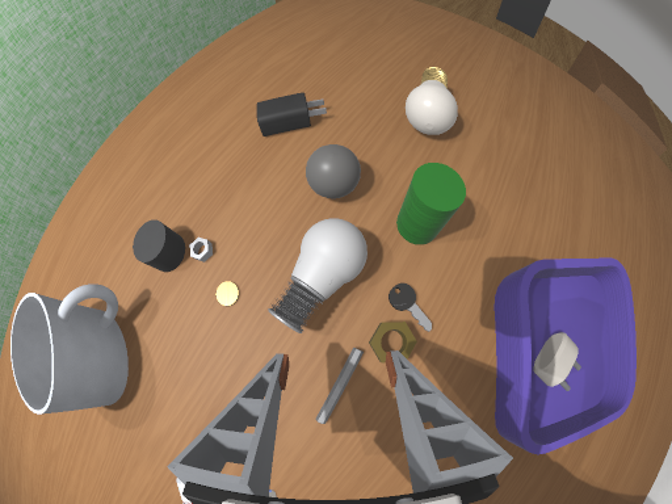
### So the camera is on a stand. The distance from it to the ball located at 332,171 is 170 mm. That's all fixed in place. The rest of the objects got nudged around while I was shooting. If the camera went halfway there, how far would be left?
It works out to 85 mm.

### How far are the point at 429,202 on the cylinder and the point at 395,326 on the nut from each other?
It comes to 76 mm.

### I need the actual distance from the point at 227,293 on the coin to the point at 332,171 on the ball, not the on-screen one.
Straight line: 111 mm.

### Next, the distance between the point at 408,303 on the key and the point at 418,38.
Straight line: 344 mm.

